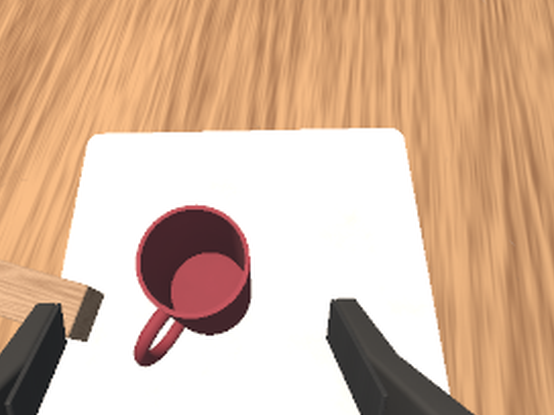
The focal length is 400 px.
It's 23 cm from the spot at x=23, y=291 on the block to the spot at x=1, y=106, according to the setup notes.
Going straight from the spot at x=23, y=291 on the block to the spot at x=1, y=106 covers 23 cm.
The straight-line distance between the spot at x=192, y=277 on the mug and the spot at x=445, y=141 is 25 cm.
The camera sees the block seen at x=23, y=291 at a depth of 28 cm.
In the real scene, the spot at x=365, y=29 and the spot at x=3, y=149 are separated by 40 cm, point to point.
